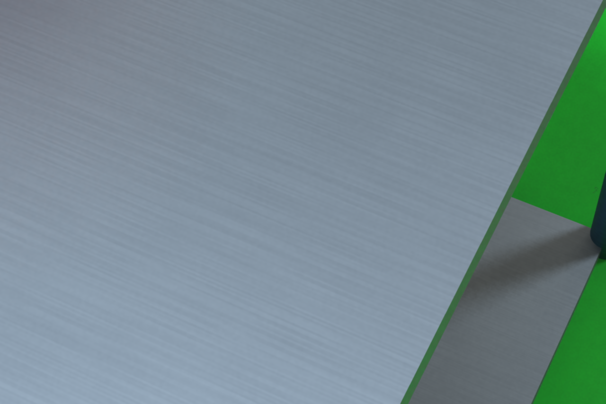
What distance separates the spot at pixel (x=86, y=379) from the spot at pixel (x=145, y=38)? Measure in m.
approx. 0.07 metres
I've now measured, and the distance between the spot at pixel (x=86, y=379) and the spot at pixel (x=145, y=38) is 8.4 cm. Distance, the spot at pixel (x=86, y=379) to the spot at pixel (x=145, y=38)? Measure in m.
0.084 metres
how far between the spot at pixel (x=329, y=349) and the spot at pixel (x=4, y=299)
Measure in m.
approx. 0.066 metres
